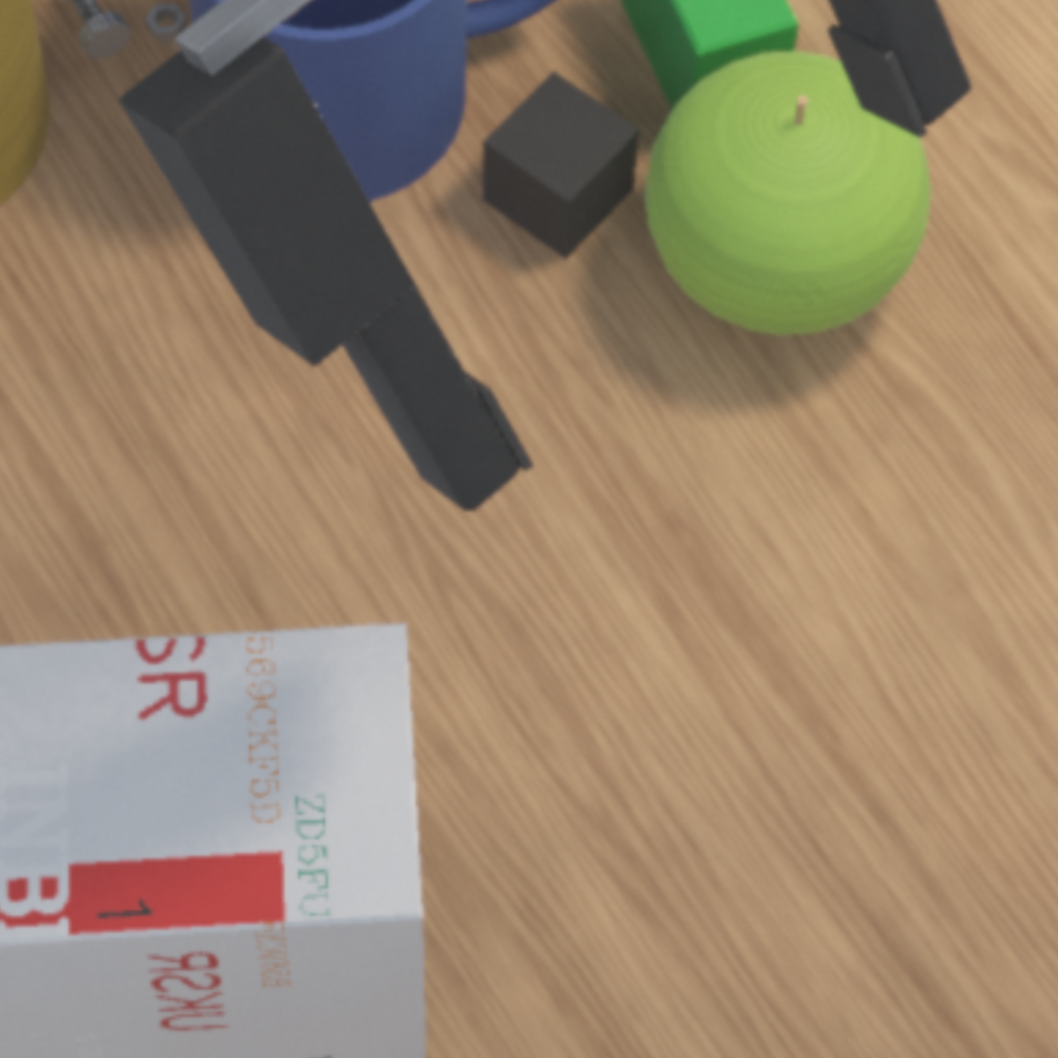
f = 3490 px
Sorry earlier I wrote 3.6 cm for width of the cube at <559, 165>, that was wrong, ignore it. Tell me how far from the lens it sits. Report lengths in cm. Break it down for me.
True span ≈ 3.9 cm
Edges: (503, 124), (617, 205)
Span in pixels = √((617 − 503)² + (205 − 124)²) = 140 px
Distance from the camera = focal length × true span ÷ span in pixels = 3490 × 3.9 ÷ 140 = 97.2 cm
